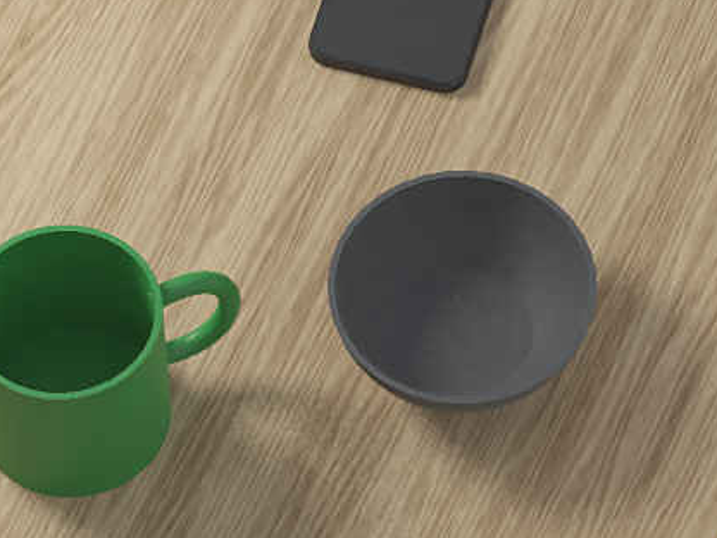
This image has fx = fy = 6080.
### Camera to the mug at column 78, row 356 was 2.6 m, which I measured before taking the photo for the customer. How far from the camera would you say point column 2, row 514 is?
2.6 m

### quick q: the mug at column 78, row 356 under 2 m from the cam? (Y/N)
N

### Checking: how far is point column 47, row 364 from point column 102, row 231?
0.1 m

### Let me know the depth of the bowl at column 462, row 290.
2.6 m

